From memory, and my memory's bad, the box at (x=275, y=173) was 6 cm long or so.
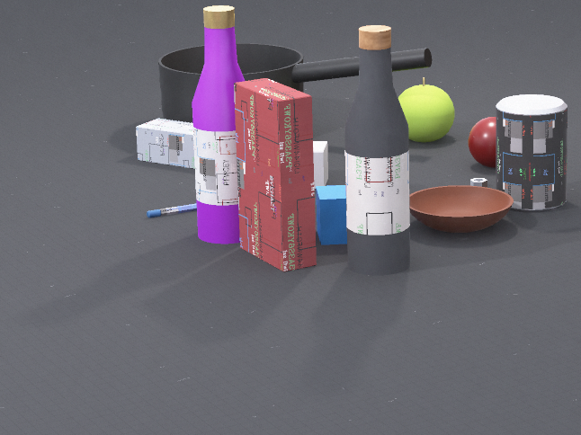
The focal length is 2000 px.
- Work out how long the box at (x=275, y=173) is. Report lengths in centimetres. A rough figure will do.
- Approximately 18 cm
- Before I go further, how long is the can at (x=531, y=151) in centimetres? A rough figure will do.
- Approximately 12 cm
